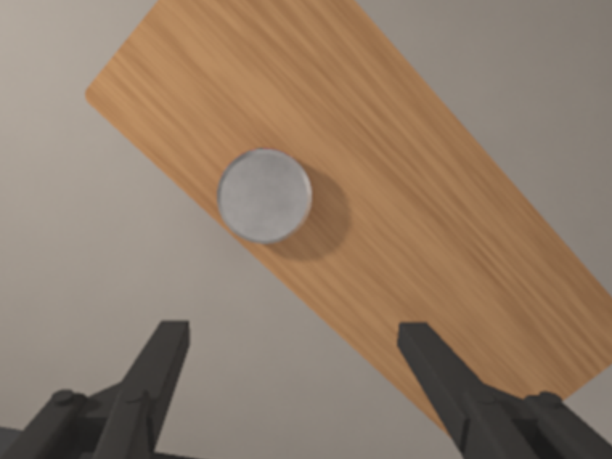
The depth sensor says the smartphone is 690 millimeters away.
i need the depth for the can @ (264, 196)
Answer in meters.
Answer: The camera is 0.394 m from the can @ (264, 196).
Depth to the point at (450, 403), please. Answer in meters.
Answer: 0.103 m.
